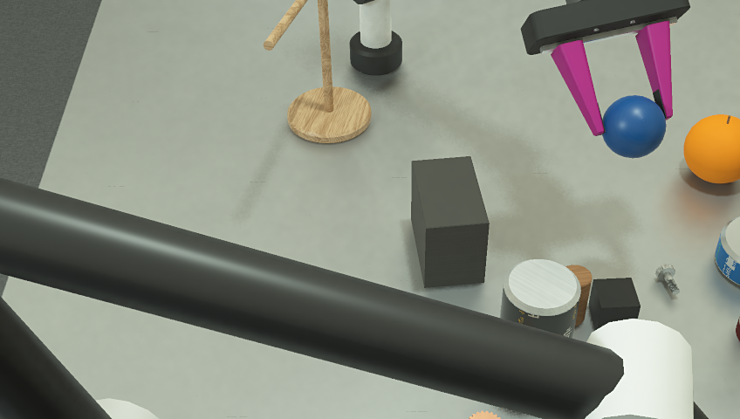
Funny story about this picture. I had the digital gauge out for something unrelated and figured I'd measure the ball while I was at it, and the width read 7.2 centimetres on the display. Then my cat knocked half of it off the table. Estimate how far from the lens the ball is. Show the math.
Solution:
True span: about 7.2 cm (your figure)
Edges: (604, 126), (665, 126)
Span in pixels = 665 - 604 = 61 px
Focal length: about 1000 px
Depth = focal length * true span / span in pixels = 1000 * 7.2 / 61 = 118.0 cm
